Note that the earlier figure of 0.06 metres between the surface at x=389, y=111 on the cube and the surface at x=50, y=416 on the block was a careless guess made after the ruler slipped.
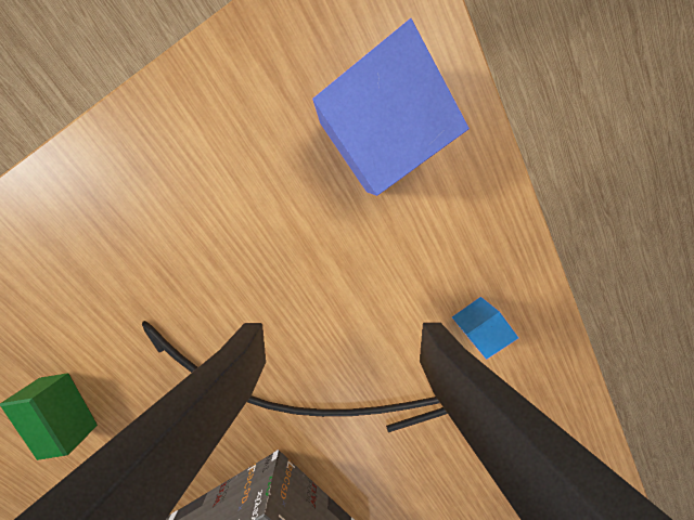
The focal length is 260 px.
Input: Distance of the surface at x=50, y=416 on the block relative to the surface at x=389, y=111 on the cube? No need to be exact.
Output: 0.28 metres.
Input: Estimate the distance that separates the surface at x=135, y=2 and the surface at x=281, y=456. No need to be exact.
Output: 1.37 metres.
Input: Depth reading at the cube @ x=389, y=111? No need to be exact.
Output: 0.11 metres.
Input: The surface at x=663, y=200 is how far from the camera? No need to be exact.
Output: 1.12 metres.
